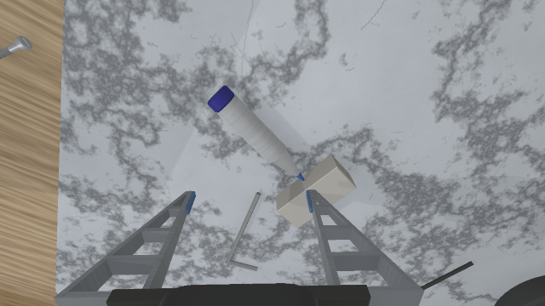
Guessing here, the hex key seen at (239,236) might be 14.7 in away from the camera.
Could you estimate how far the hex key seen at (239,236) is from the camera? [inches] The hex key seen at (239,236) sits about 9.2 in away.
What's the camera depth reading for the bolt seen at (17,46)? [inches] Looks like 6.3 in.
